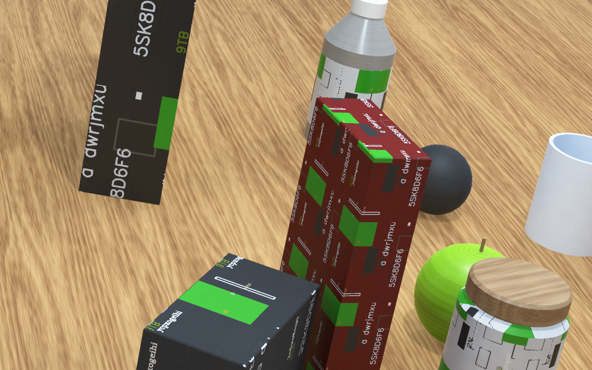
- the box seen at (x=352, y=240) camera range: 94.4 cm
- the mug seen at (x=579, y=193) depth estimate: 125.5 cm
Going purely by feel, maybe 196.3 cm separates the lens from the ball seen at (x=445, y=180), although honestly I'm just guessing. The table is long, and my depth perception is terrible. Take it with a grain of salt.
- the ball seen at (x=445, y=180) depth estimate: 126.2 cm
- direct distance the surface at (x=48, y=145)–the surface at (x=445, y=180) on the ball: 31.5 cm
